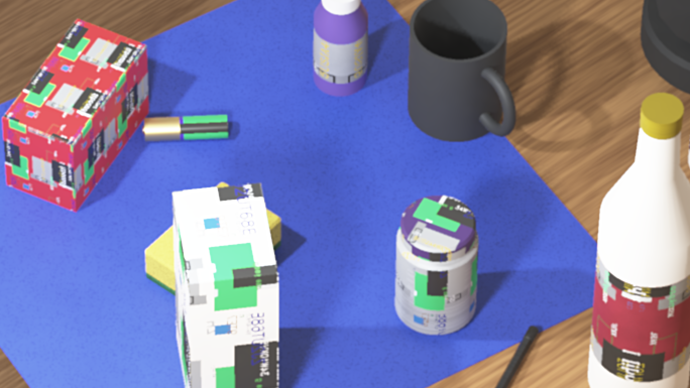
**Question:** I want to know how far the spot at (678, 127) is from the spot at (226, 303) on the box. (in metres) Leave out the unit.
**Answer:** 0.36

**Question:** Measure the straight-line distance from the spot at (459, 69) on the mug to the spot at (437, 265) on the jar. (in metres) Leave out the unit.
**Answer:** 0.2

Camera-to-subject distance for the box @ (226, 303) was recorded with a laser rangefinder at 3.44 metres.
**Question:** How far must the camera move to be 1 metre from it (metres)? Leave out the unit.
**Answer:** 2.44

